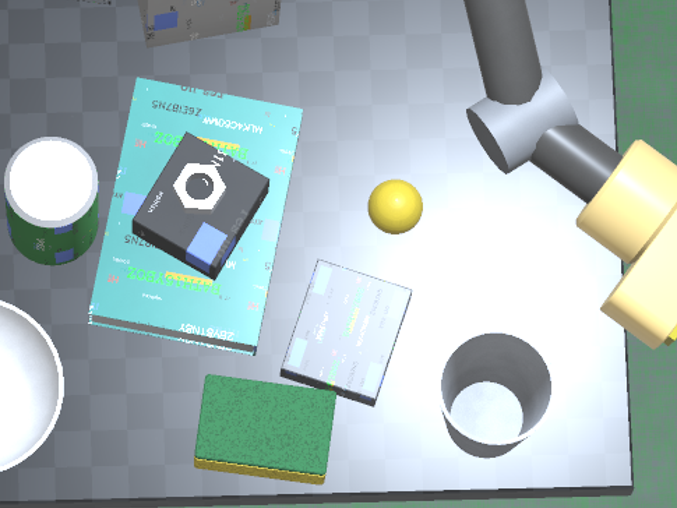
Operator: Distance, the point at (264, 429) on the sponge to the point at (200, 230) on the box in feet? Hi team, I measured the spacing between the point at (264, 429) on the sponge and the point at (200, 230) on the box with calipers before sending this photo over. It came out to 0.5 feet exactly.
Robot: 0.5
